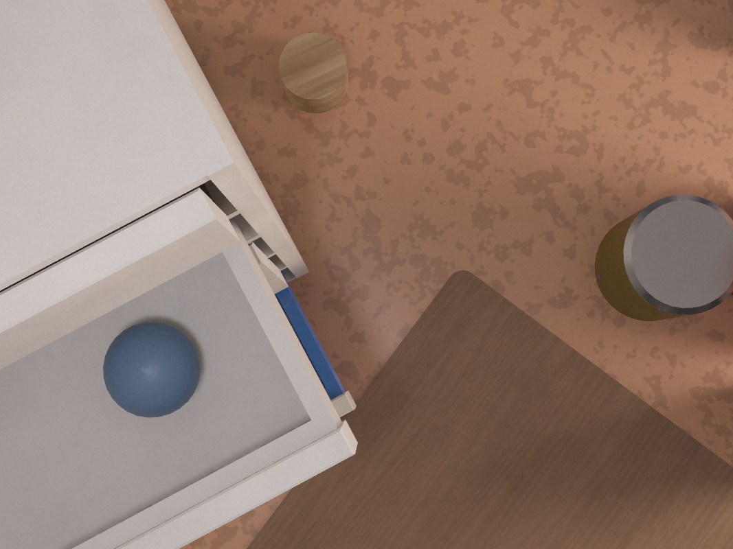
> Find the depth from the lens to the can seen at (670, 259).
Approximately 0.77 m.
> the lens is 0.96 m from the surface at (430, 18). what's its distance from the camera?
0.96 m from the camera.
